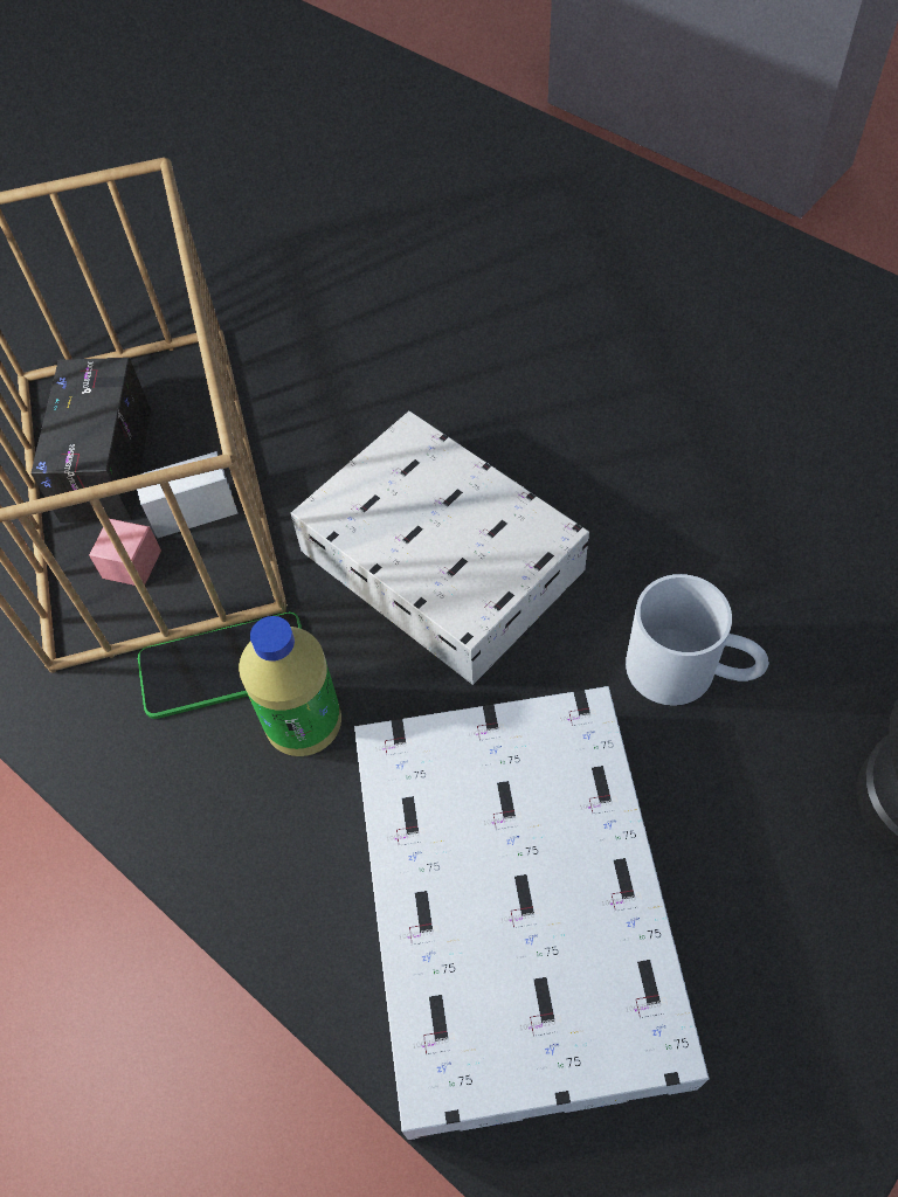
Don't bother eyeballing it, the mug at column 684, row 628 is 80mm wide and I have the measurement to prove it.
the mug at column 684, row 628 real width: 80mm
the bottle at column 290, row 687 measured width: 54mm
